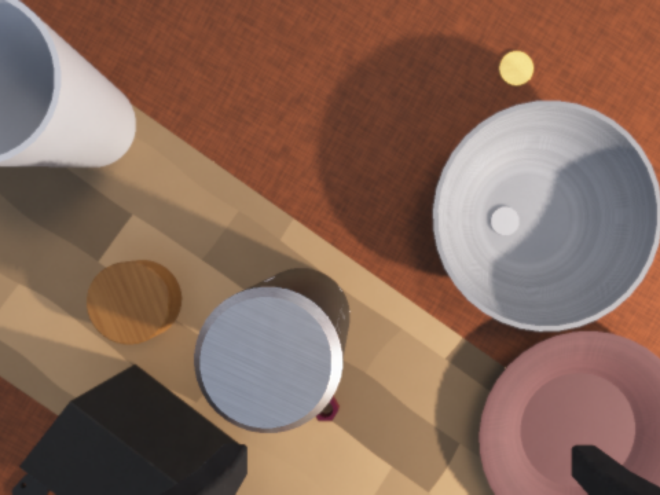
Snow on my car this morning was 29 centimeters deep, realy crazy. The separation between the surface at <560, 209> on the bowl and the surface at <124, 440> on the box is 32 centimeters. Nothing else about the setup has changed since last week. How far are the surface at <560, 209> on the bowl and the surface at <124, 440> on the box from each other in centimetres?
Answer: 32 centimeters
